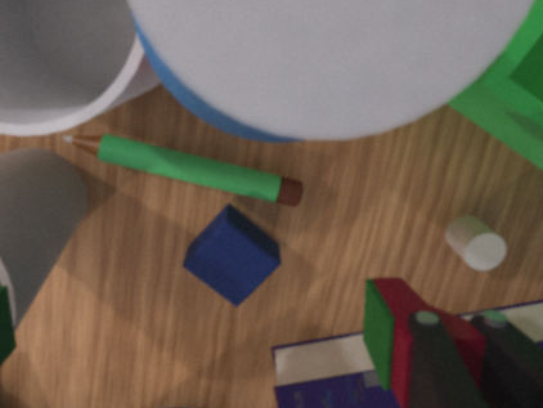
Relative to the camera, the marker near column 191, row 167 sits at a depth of 19.2 cm.
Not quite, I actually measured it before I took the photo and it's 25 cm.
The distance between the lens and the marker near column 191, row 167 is 25 cm.
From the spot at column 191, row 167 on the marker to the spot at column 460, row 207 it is 17.3 cm.
